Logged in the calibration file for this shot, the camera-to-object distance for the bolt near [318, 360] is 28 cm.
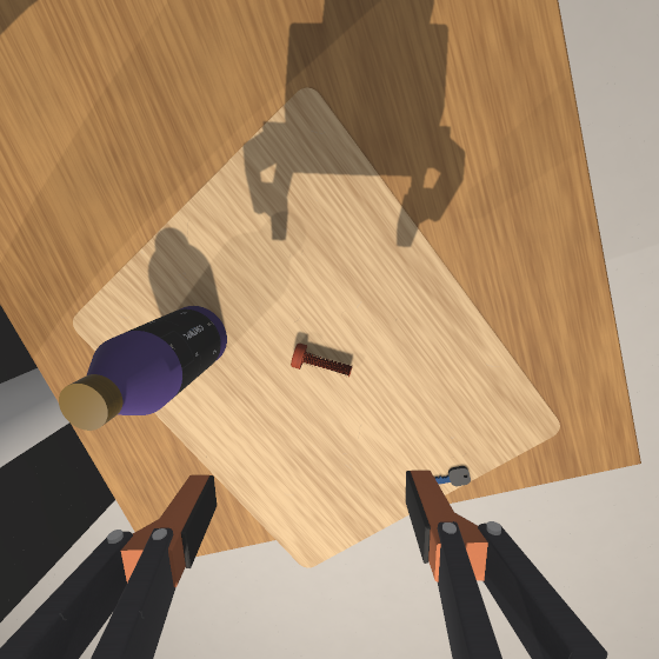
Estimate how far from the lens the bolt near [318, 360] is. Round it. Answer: 28 cm
